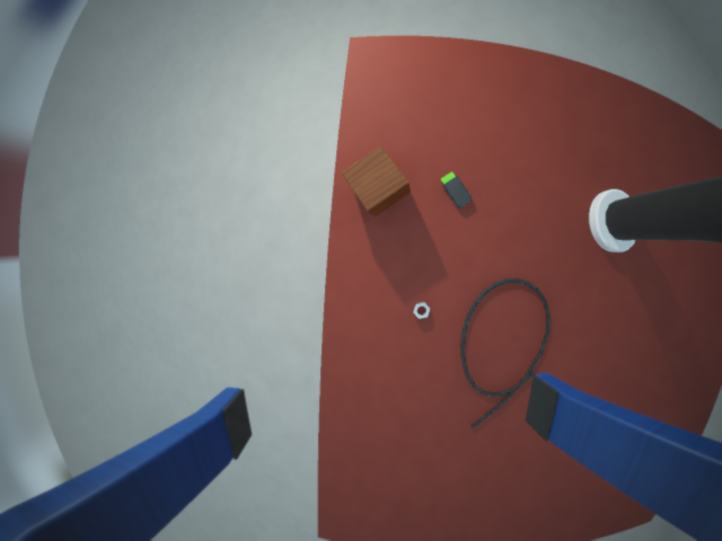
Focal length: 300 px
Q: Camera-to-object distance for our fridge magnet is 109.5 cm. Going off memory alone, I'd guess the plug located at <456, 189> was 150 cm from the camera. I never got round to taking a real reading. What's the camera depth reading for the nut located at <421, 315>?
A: 37.9 cm
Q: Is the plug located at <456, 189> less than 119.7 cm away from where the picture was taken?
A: yes
